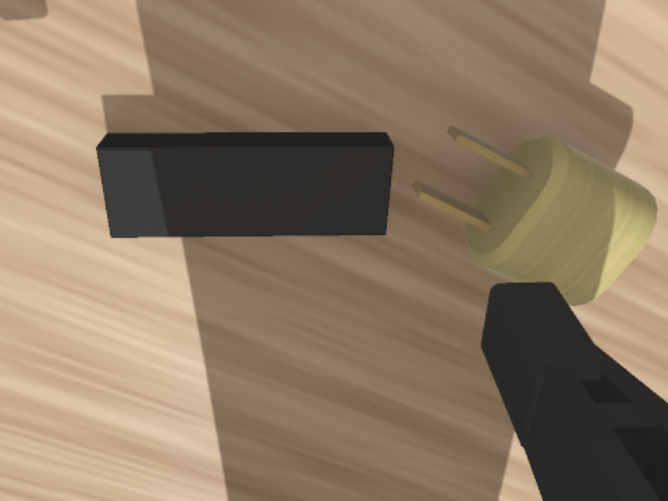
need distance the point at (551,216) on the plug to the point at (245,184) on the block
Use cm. 5.8 centimeters
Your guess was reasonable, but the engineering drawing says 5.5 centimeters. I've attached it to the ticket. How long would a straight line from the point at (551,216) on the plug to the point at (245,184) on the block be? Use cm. 5.5 centimeters
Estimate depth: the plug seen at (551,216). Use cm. 10.4 centimeters
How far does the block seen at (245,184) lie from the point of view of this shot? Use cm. 10.8 centimeters
